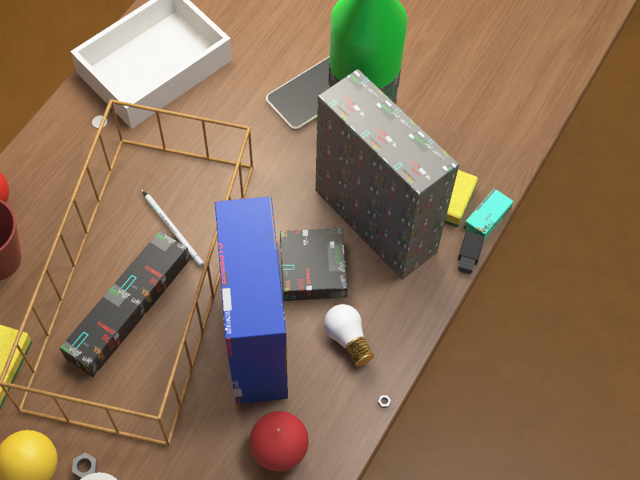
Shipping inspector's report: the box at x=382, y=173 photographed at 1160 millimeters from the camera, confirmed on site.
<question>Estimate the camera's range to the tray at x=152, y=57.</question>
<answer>1457 millimeters</answer>
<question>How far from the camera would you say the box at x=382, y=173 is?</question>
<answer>1160 millimeters</answer>
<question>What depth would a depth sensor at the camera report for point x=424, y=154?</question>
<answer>1142 millimeters</answer>
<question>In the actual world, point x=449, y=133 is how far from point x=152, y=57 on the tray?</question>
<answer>426 millimeters</answer>
